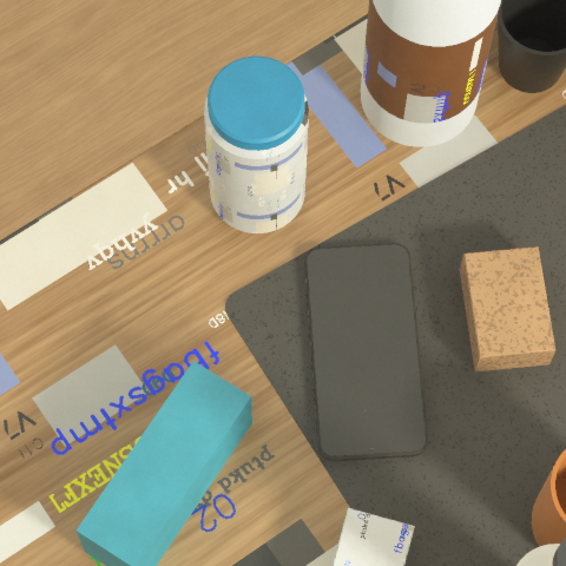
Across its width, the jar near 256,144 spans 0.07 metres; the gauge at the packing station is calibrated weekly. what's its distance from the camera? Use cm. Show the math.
Actual size = 7.0 cm, as given
Endpoints: (206, 145), (307, 145)
Apparent size = 307 - 206 = 101 px
Focal length ≈ 1840 px
Distance = focal length × actual size / apparent size = 1840 × 7.0 / 101 = 127.5 cm
